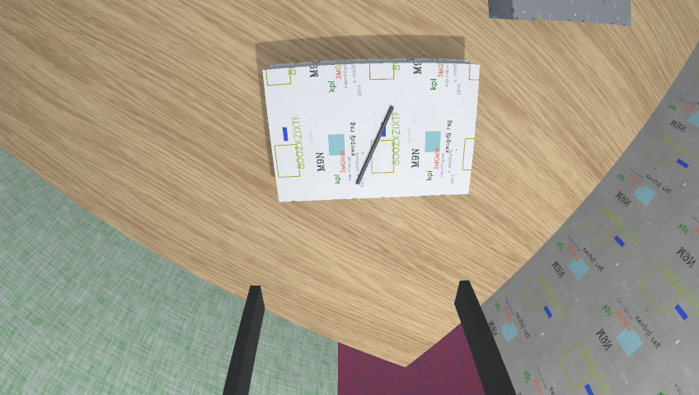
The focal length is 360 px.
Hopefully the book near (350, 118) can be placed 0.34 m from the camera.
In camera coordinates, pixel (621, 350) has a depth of 0.42 m.
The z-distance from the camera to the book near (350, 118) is 0.308 m.
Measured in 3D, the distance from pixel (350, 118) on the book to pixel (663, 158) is 0.618 m.
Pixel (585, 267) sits 0.568 m from the camera.
